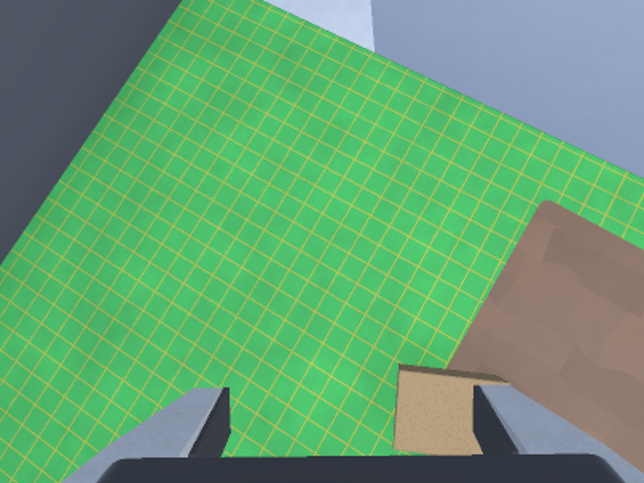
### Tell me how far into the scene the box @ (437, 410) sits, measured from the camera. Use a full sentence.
Seen from the camera, the box @ (437, 410) lies at a depth of 360 mm.

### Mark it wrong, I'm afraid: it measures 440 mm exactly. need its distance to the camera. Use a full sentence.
The distance from the camera to the box @ (437, 410) is 440 mm.

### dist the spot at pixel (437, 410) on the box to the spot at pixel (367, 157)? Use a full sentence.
As the crow flies, the spot at pixel (437, 410) on the box to the spot at pixel (367, 157) is 280 mm.

